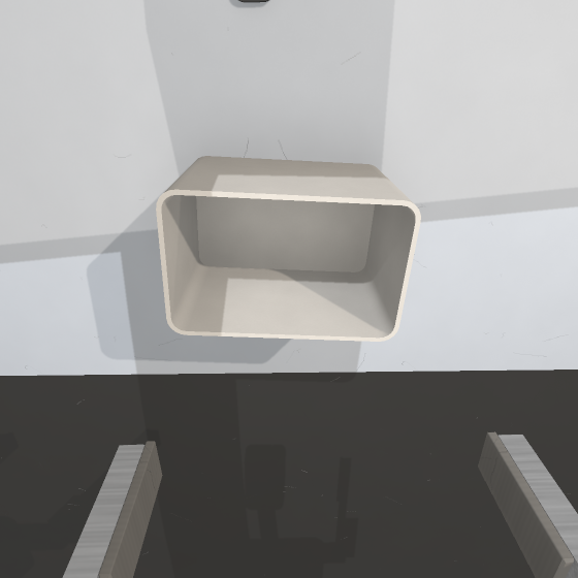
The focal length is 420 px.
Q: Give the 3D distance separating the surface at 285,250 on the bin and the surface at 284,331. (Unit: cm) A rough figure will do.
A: 8 cm.
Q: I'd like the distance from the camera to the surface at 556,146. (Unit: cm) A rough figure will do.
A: 25 cm.
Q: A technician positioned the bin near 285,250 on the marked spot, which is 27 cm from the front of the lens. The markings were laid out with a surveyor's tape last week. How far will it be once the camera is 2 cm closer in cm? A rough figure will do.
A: 25 cm.
